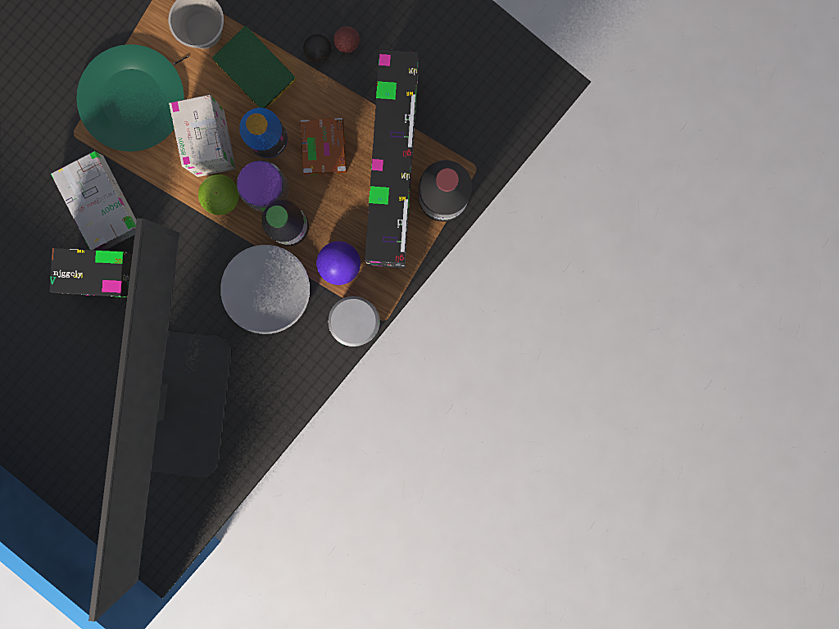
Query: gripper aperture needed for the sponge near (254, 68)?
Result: 0.07 m.
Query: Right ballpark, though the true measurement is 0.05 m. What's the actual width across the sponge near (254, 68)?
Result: 0.05 m.
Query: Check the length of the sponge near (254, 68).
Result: 0.08 m.
